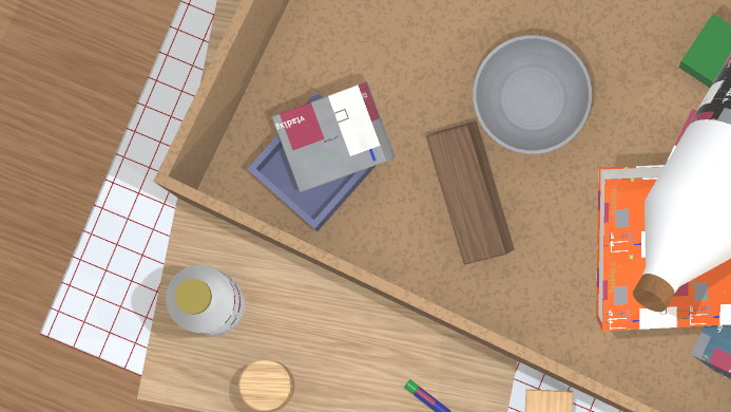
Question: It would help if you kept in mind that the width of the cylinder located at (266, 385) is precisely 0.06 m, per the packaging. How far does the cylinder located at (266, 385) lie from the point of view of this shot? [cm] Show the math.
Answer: Physical span = 6.0 cm, as given
Edges: (239, 378), (293, 392)
Apparent span = sqrt((293 - 239)**2 + (392 - 378)**2) = 56 px
Focal length ~ 3330 px
Depth = focal length * physical span / apparent span = 3330 * 6.0 / 56 = 356.8 cm
